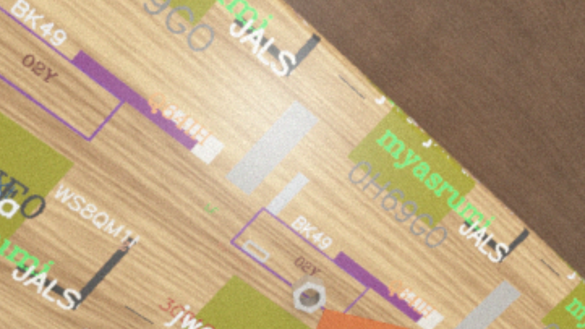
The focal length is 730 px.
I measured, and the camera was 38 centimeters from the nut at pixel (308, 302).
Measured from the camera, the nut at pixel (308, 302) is 38 centimeters away.
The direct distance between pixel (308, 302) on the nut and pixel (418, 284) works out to 6.1 centimeters.
